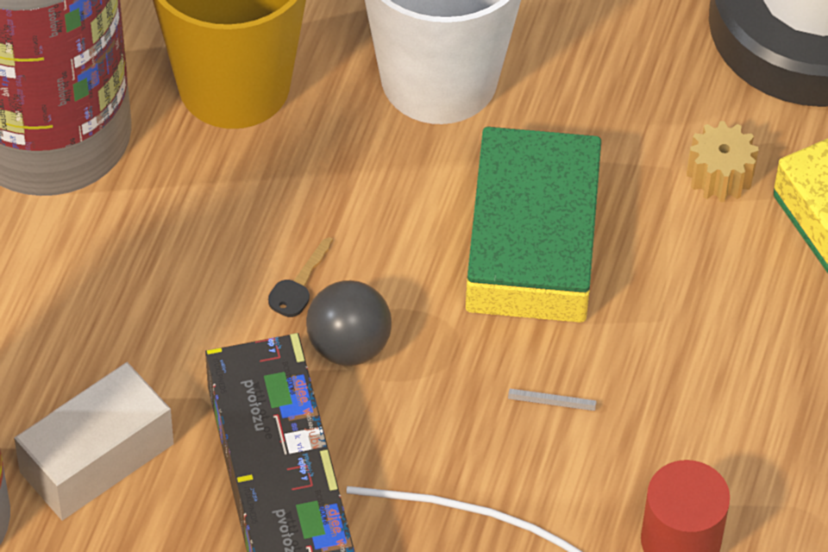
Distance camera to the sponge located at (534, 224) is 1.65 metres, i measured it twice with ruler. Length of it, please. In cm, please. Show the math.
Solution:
Depth = 165.0 cm (given)
Endpoints: (525, 317), (542, 131)
Size in the image = sqrt((542 - 525)^2 + (317 - 131)^2) = 187 px
Focal length ≈ 3240 px
Real size = depth * size in the image / focal length = 165.0 * 187 / 3240 = 9.5 cm
